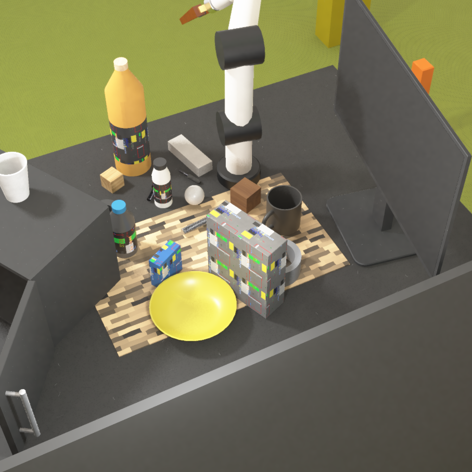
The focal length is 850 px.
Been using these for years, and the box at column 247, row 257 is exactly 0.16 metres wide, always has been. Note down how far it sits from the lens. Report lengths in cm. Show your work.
Physical span ~ 16.0 cm (your figure)
Edges: (206, 229), (284, 284)
Span in pixels = sqrt((284 - 206)**2 + (284 - 229)**2) = 95 px
Depth = focal length * physical span / span in pixels = 850 * 16.0 / 95 = 143.2 cm
